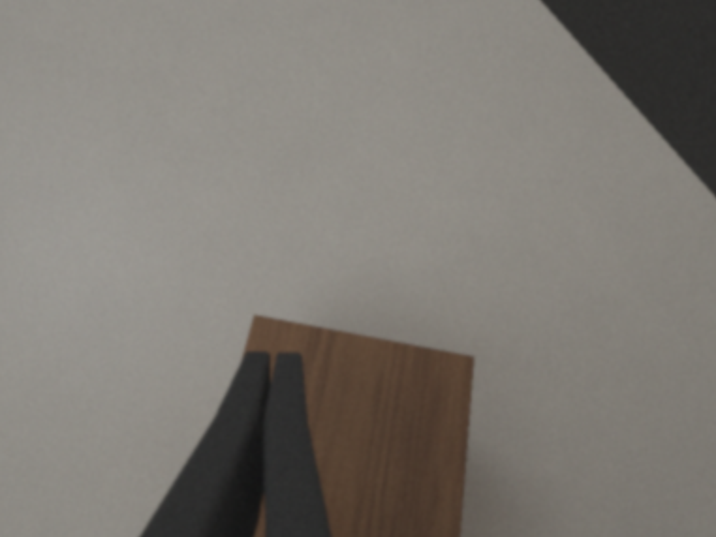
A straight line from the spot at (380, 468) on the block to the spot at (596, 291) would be 0.121 m long.
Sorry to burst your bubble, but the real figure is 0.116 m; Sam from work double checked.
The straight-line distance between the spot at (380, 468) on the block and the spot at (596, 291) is 0.116 m.
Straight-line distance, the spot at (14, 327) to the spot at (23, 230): 0.037 m.
